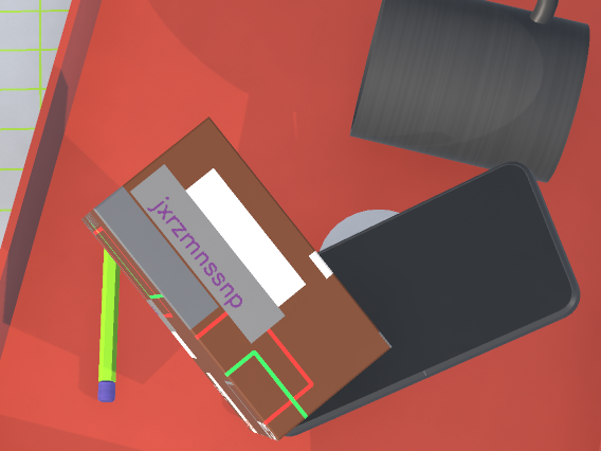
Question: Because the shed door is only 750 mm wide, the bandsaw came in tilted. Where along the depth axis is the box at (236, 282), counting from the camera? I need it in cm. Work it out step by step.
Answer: Real span ≈ 12.5 cm
Edge pixels: (145, 168), (329, 399)
Apparent span = √((329 - 145)² + (399 - 168)²) = 295 px
Focal length ≈ 1800 px
Depth = focal length × real span / apparent span = 1800 × 12.5 / 295 = 76.3 cm
